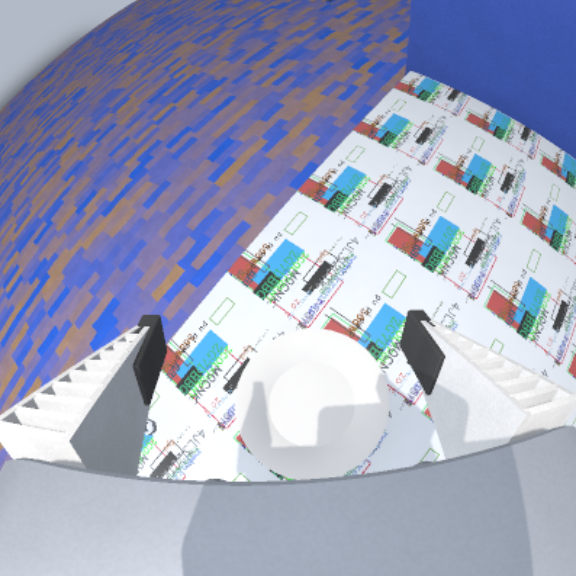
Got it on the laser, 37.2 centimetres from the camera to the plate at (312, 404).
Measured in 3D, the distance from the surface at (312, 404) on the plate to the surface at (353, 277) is 16.6 centimetres.
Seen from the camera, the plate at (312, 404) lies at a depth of 37.2 centimetres.
